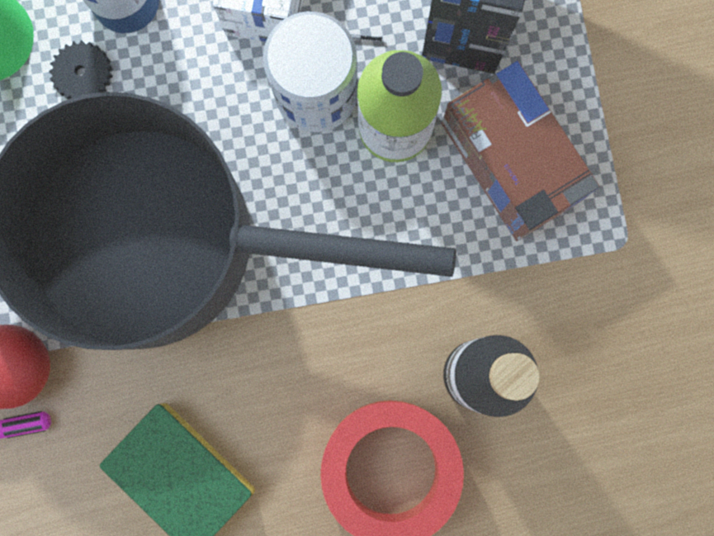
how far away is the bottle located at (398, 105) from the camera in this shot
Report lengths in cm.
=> 78.4 cm
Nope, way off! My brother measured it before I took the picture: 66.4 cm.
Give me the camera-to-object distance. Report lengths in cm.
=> 66.4 cm
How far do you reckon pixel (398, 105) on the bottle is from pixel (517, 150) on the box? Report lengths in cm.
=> 10.3 cm
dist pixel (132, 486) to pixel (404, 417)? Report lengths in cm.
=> 19.6 cm
